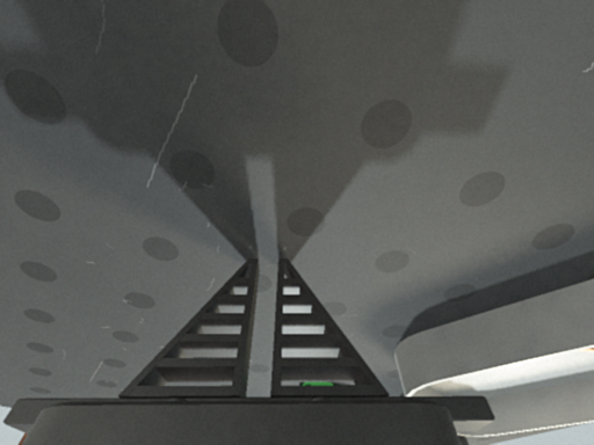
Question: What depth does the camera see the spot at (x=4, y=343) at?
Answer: 176 mm

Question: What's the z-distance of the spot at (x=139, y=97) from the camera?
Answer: 79 mm

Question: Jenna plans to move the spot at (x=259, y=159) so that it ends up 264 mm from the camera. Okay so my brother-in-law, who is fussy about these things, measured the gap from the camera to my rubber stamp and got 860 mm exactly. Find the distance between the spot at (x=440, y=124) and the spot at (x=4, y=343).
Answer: 267 mm

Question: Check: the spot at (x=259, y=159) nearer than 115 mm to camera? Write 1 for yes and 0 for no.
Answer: 1

